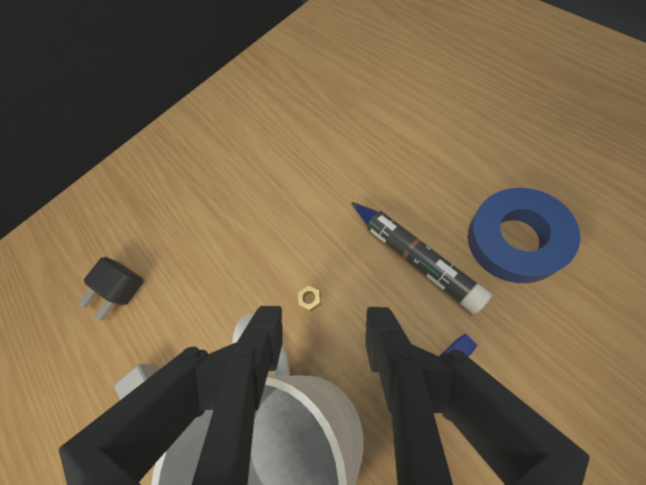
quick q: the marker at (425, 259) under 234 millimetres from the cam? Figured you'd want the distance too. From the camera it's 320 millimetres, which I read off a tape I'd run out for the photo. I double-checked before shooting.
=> no
